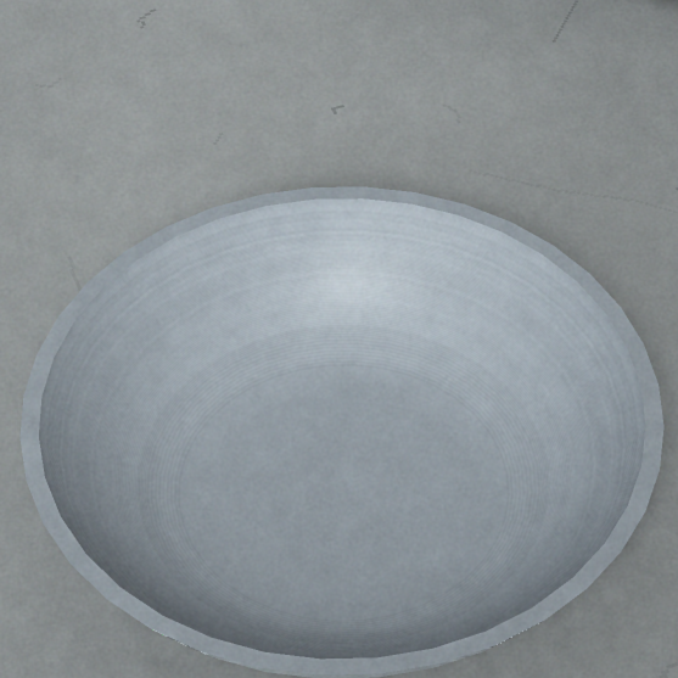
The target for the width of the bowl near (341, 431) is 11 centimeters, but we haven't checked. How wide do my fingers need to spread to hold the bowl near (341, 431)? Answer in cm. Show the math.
Depth ≈ 43.7 cm
Edge pixels: (21, 440), (662, 425)
Apparent size = √((662 − 21)² + (440 − 425)²) = 641 px
Focal length ≈ 2680 px
Real size = depth × apparent size / focal length = 43.7 × 641 / 2680 = 10.5 cm
